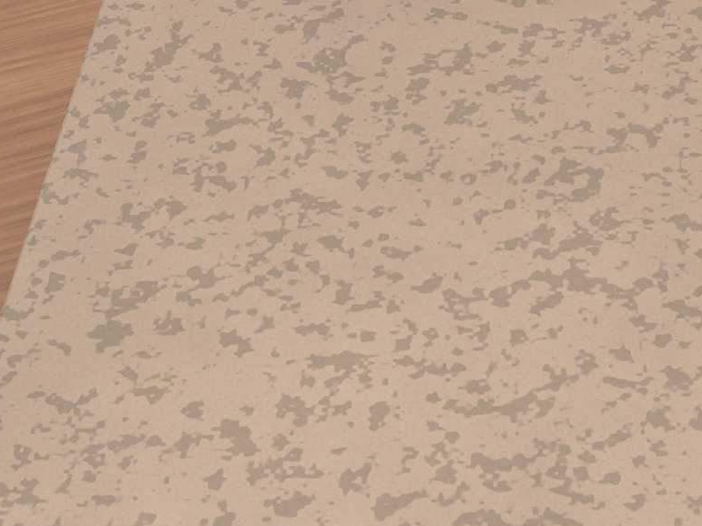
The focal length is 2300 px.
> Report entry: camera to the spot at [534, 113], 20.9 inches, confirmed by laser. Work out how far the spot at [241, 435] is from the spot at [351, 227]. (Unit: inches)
2.5
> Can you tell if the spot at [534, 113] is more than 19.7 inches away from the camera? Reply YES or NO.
YES
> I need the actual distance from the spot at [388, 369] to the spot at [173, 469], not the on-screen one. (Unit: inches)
1.9
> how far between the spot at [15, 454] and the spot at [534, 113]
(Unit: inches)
5.8
